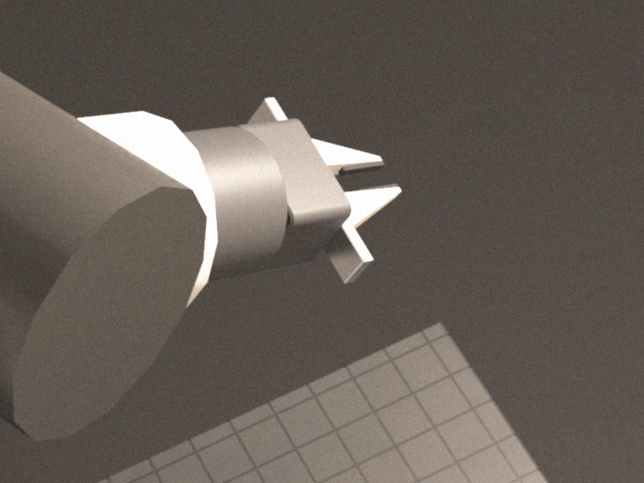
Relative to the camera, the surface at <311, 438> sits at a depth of 101.8 cm.
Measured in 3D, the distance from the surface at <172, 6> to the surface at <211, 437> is 122.4 cm.
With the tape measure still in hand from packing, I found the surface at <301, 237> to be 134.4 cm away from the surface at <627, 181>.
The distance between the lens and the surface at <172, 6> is 216.9 cm.
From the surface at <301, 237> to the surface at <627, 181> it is 134.4 cm.
